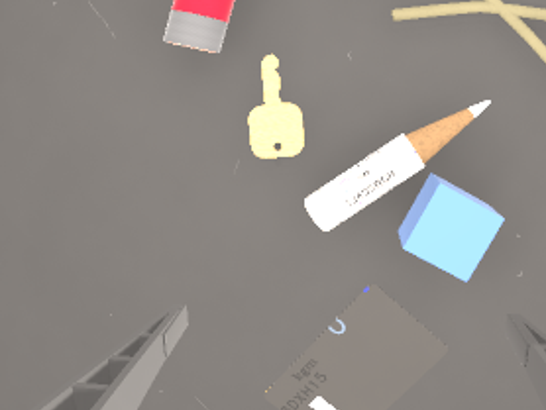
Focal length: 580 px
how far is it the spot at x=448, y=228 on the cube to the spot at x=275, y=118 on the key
0.092 metres

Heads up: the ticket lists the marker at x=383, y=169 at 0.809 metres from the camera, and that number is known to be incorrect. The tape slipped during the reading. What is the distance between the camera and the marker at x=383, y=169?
0.244 metres

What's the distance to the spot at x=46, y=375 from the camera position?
0.311 metres

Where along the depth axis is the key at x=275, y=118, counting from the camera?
0.262 metres

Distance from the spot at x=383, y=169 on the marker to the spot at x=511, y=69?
0.077 metres

